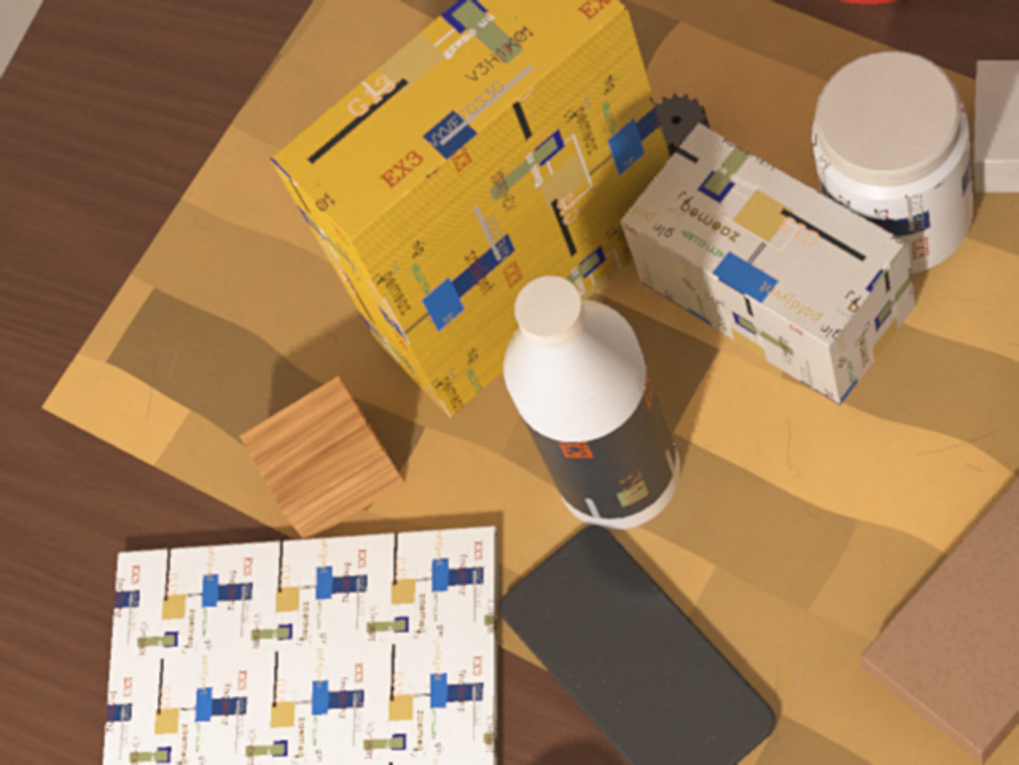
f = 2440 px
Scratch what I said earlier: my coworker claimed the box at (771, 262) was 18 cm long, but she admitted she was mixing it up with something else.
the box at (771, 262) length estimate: 14.6 cm.
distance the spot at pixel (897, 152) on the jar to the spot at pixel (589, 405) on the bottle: 20.4 cm.
